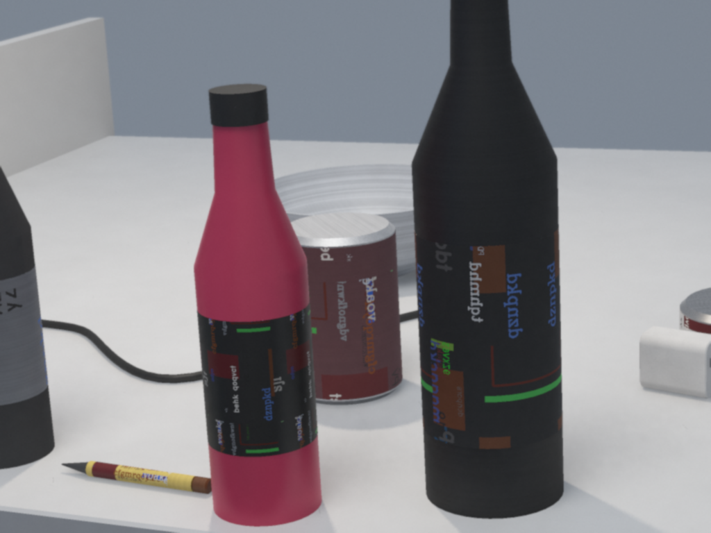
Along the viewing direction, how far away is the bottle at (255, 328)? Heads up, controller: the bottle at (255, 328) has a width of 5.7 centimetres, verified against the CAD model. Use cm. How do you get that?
Actual size ≈ 5.7 cm (your figure)
Edge pixels: (196, 309), (309, 300)
Size in the image = sqrt((309 - 196)^2 + (309 - 300)^2) = 113 px
Focal length ≈ 1650 px
Distance = focal length * actual size / size in the image = 1650 * 5.7 / 113 = 83.2 cm
